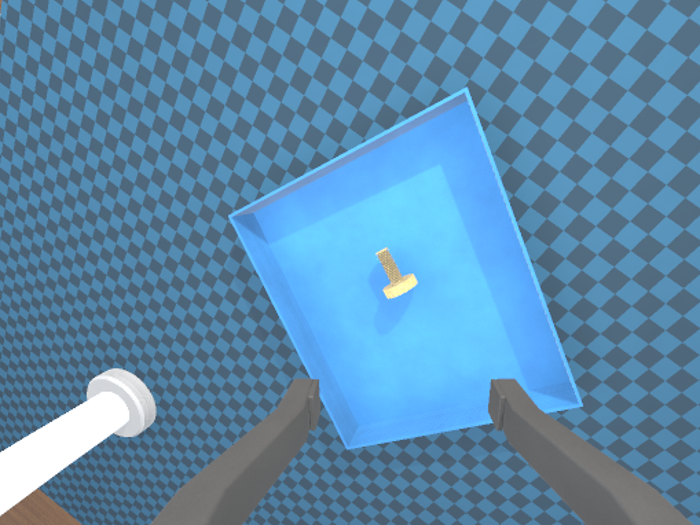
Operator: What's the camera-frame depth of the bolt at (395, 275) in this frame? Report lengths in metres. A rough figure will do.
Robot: That's 0.29 meters.
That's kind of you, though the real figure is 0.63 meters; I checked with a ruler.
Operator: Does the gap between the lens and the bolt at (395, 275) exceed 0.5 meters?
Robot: yes
